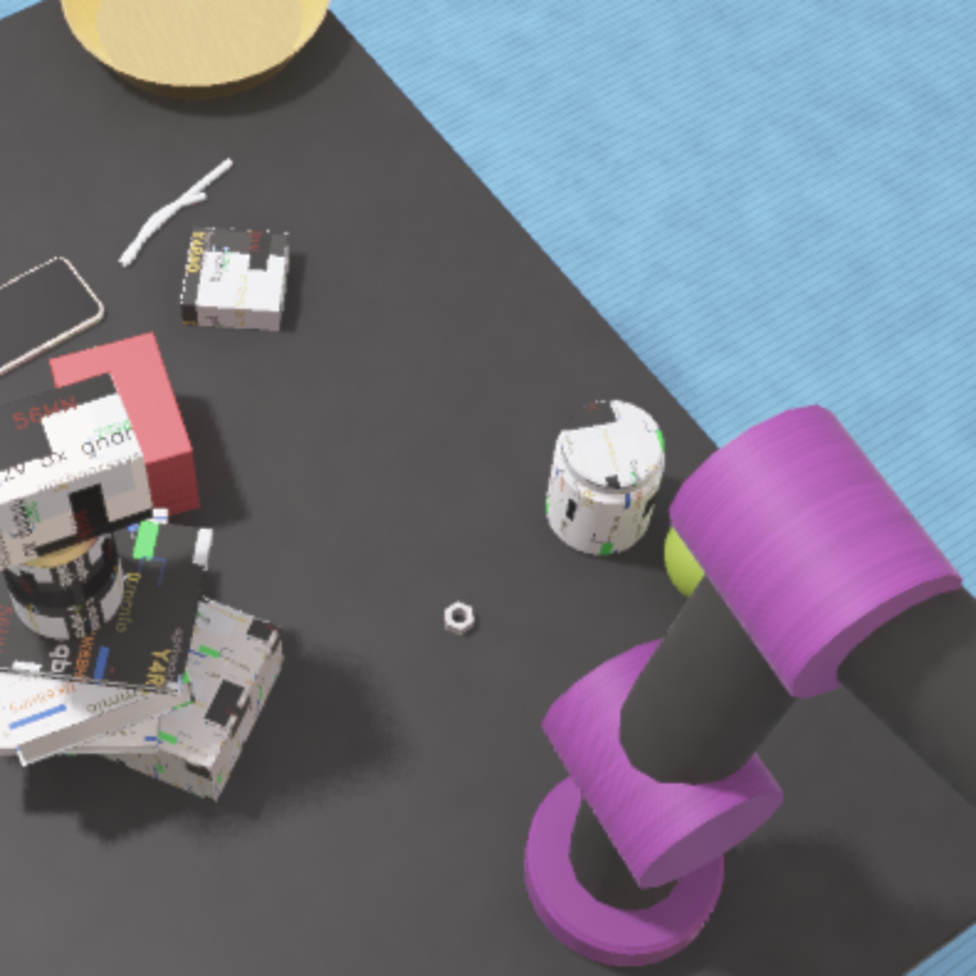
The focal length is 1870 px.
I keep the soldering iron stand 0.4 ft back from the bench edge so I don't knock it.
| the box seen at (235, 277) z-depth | 4.9 ft. |
